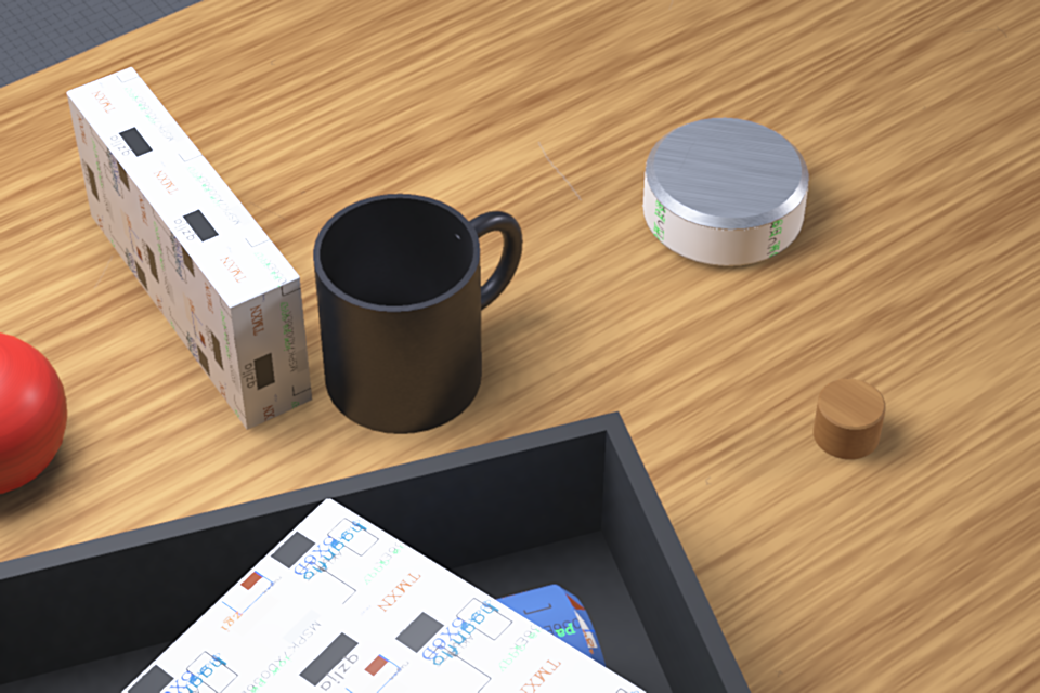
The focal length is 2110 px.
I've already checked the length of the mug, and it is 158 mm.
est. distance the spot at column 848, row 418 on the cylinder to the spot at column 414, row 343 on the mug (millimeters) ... 287
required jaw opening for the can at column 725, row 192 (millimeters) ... 115
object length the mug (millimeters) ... 158
